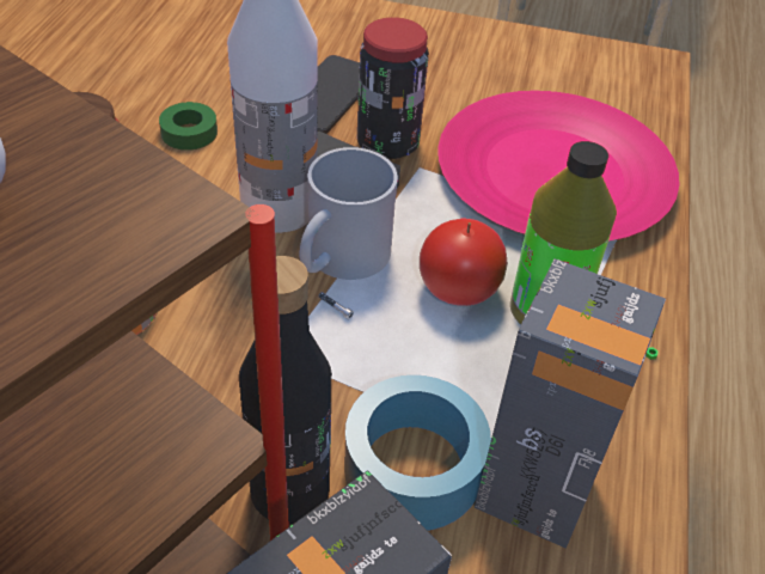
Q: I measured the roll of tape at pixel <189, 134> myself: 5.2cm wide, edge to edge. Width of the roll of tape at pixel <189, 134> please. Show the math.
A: Physical size ≈ 5.2 cm (your figure)
Answer: 5.2 cm
